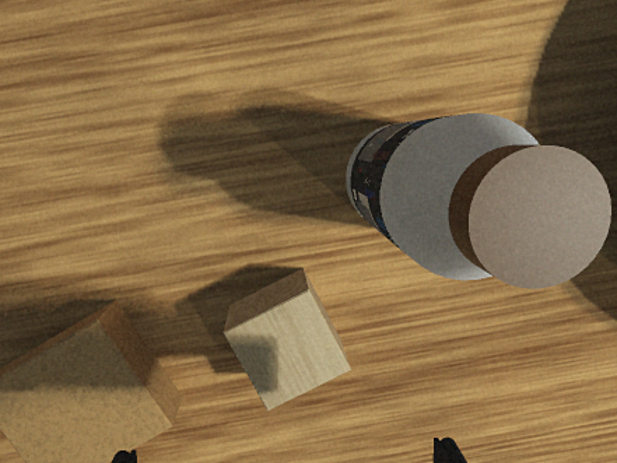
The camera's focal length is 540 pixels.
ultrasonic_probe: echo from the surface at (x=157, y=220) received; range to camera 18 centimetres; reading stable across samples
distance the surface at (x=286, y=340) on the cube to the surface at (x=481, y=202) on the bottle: 8.9 centimetres
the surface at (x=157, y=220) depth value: 18 centimetres
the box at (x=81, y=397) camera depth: 16.6 centimetres
